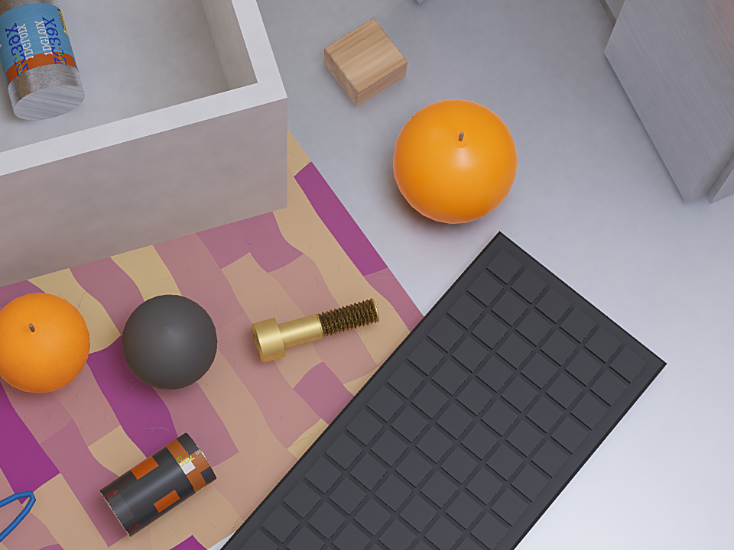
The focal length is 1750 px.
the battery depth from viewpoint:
101.1 cm
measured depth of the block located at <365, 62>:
110.5 cm
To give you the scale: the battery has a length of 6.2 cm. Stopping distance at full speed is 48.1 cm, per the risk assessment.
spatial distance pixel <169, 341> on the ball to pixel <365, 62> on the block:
22.9 cm
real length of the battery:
6.2 cm
